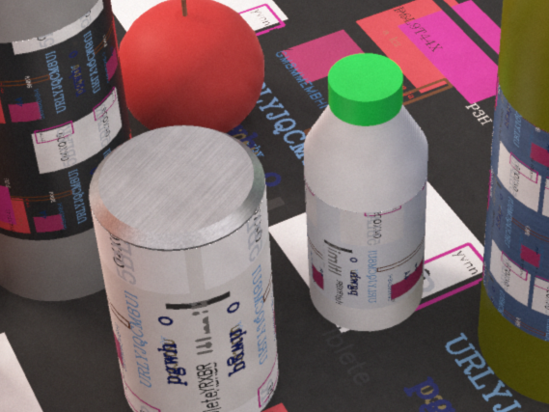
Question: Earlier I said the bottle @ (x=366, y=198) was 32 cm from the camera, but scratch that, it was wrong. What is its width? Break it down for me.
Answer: Distance ≈ 60.5 cm
Edges: (305, 192), (425, 192)
Apparent span = 425 − 305 = 120 px
Focal length ≈ 1450 px
True span = distance × apparent span ÷ focal length = 60.5 × 120 ÷ 1450 = 5.0 cm
